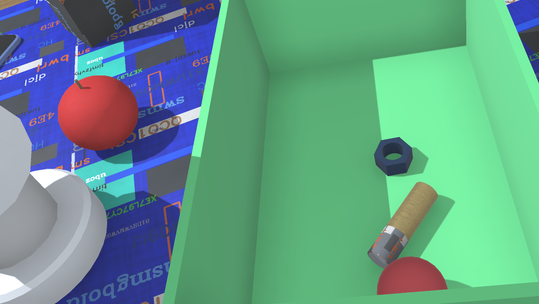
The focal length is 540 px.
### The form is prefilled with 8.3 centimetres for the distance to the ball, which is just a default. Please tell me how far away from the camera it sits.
About 31.6 centimetres.

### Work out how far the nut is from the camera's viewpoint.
About 42.8 centimetres.

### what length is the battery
About 6.7 centimetres.

